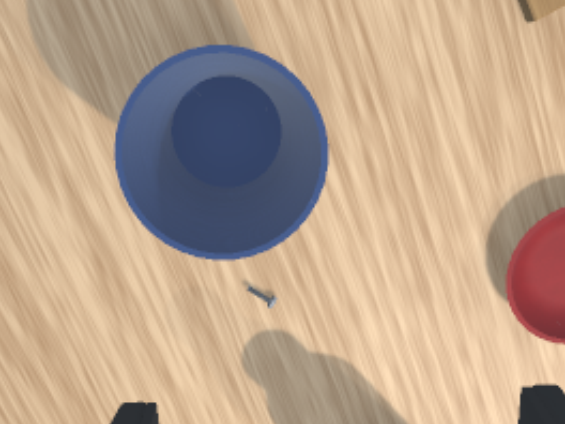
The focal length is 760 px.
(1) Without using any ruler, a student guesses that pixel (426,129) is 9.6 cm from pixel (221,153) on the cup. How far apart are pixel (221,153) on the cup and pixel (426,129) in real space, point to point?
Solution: 10.7 cm
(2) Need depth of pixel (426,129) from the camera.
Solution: 40.2 cm
